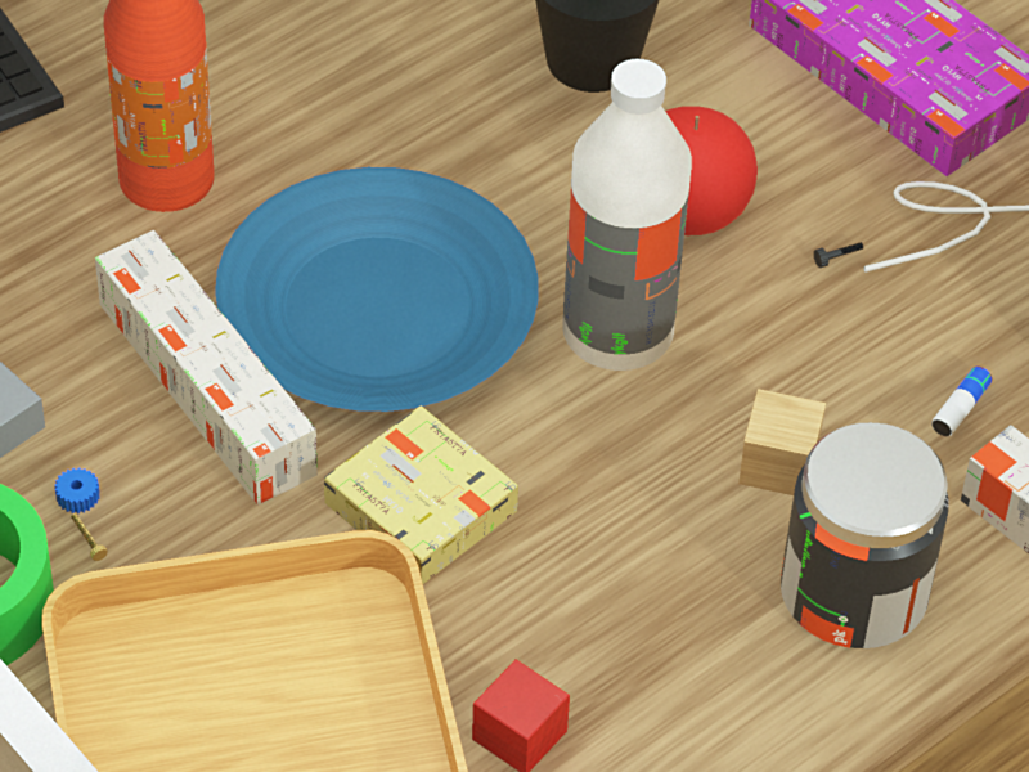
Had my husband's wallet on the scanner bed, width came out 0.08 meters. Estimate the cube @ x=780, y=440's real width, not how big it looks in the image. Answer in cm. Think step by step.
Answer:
Distance ~ 185.1 cm
Endpoints: (746, 436), (811, 449)
Size in the image = sqrt((811 - 746)**2 + (449 - 436)**2) = 66 px
Focal length ~ 3220 px
Real size = distance * size in the image / focal length = 185.1 * 66 / 3220 = 3.8 cm
